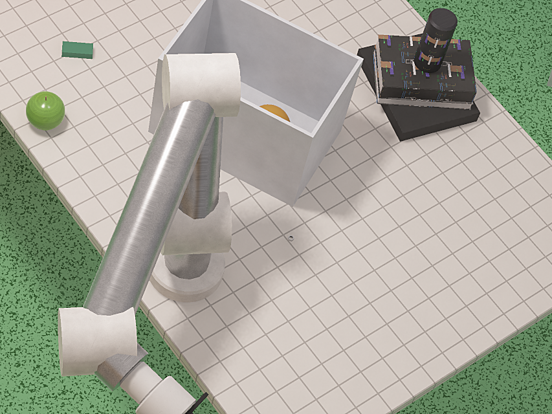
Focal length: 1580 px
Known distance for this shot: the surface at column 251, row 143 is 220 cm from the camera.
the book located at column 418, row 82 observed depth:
234 cm
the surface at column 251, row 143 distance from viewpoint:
220 cm
